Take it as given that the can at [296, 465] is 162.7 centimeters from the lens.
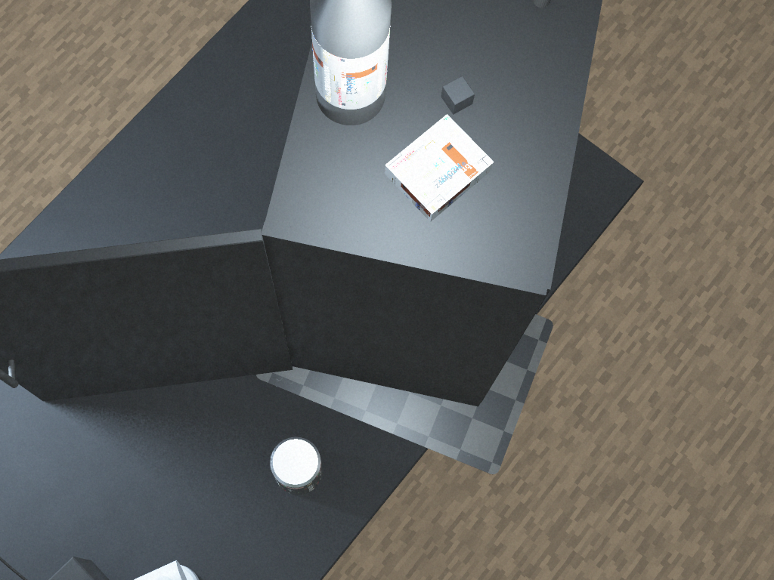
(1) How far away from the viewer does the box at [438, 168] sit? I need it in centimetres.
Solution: 116.7 cm
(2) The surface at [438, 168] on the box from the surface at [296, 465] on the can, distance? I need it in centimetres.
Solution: 62.7 cm
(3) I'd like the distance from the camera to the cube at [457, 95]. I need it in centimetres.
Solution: 119.2 cm
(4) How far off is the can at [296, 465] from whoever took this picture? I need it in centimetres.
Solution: 162.7 cm
